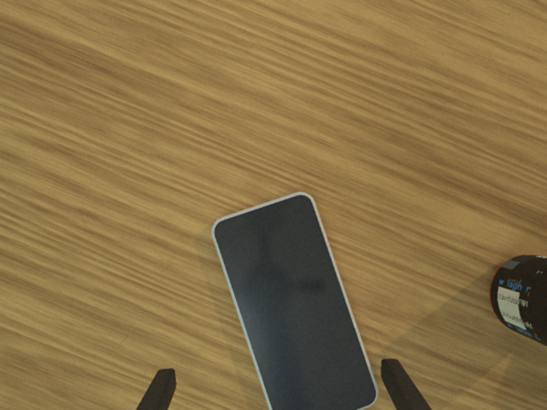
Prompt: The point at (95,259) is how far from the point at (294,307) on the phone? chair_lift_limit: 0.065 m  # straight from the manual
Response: 0.135 m.

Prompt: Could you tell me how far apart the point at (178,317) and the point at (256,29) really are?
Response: 0.202 m.

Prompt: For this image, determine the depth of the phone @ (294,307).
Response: 0.2 m.

